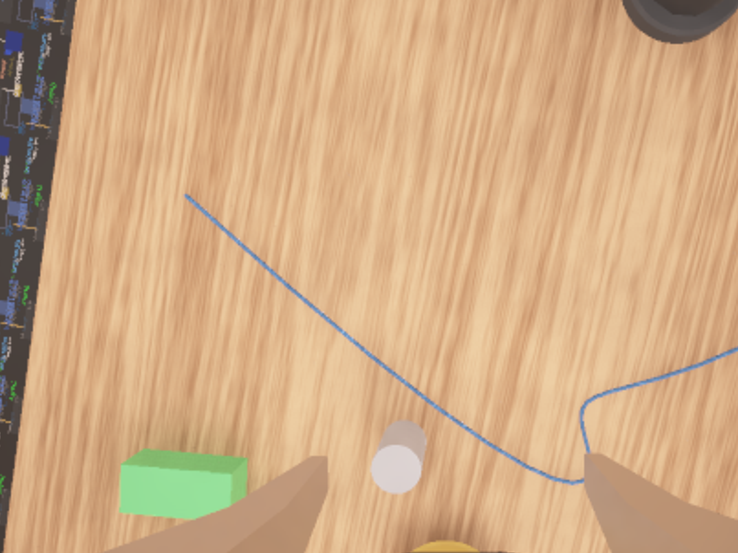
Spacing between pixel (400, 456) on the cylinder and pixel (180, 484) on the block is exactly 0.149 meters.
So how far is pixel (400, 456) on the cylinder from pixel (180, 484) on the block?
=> 0.149 meters
